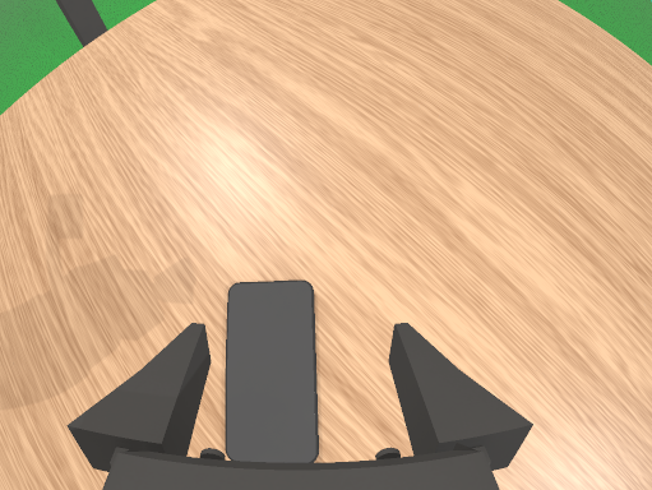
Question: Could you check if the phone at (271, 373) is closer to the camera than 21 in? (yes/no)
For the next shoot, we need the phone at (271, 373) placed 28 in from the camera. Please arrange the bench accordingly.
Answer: Yes.

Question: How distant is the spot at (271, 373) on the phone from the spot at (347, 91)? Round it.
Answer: ~12 in.

